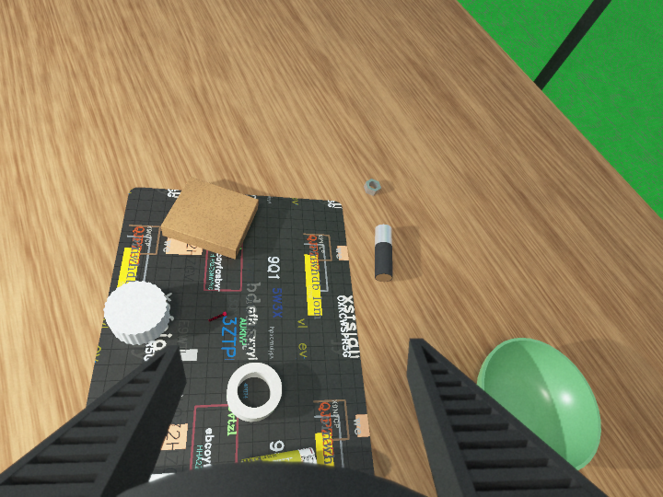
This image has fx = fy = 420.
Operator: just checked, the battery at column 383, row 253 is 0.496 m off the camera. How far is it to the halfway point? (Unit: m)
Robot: 0.248 m
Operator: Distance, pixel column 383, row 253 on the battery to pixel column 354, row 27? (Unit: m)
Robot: 0.494 m
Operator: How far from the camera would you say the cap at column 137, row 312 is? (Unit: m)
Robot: 0.388 m
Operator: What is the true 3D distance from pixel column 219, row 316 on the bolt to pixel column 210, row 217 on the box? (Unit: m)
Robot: 0.112 m
